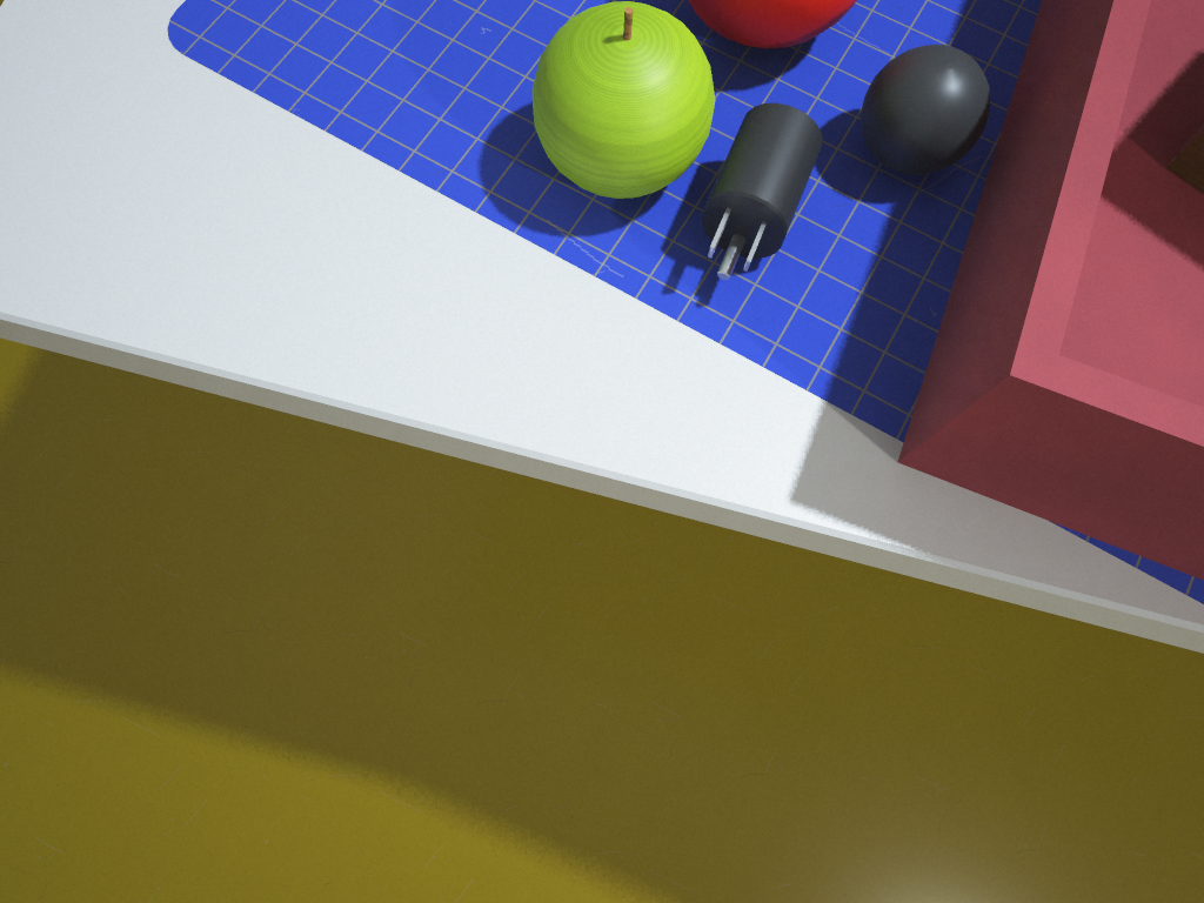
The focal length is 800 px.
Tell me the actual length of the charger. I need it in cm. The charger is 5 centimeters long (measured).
5 centimeters end to end.

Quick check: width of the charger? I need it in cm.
2 centimeters wide.

